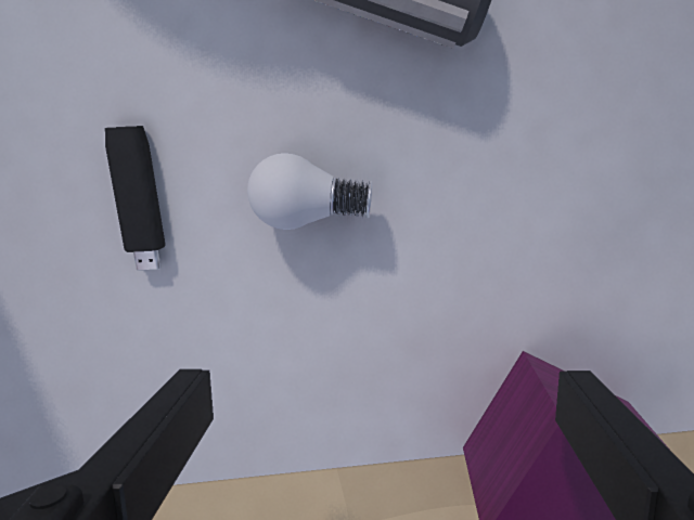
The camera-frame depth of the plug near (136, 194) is 16.8 cm.
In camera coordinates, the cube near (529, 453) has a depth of 14.5 cm.
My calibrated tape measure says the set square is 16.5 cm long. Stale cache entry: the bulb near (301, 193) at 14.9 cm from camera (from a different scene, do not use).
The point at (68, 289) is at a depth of 18.7 cm.
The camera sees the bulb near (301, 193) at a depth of 15 cm.
